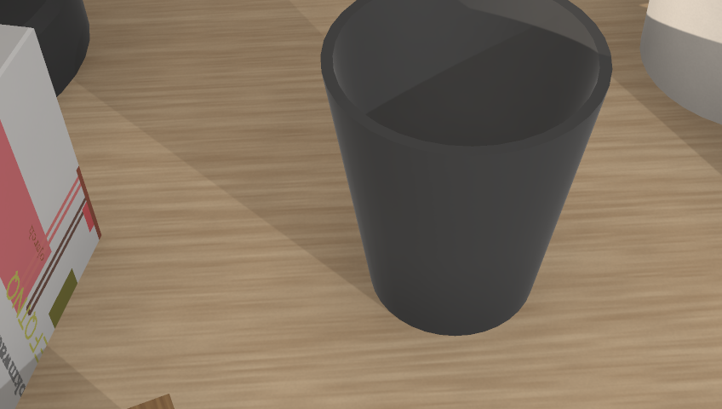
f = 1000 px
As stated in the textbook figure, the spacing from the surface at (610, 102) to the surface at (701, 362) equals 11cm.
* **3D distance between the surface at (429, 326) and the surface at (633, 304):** 6.1cm.
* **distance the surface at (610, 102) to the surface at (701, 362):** 11cm.
